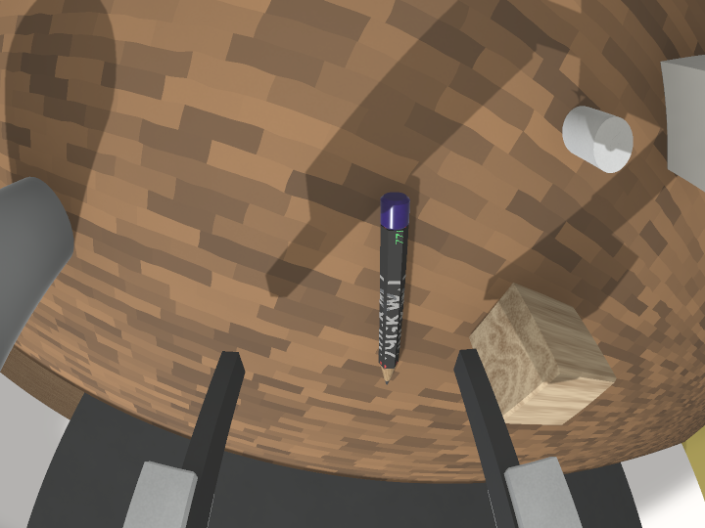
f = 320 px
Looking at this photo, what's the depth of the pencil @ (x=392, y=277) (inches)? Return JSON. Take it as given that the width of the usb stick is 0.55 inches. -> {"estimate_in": 4.3}
